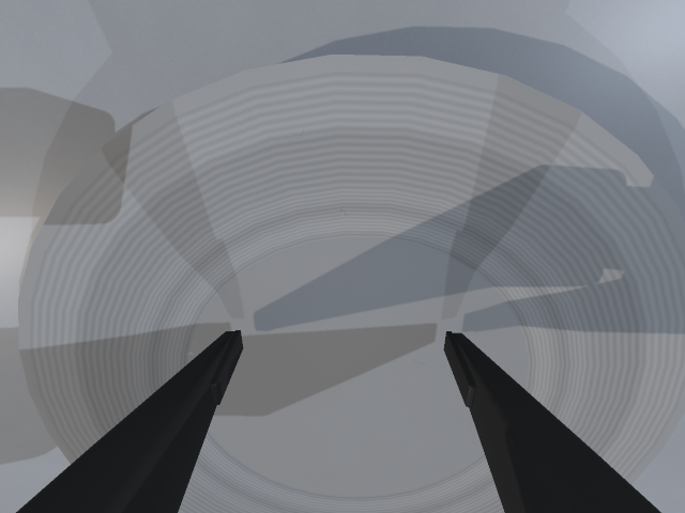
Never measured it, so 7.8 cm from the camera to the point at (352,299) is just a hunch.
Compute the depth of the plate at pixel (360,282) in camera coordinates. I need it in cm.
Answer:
10.9 cm
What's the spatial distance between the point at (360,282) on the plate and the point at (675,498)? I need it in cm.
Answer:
18.4 cm
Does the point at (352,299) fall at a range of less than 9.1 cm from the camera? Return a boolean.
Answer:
false
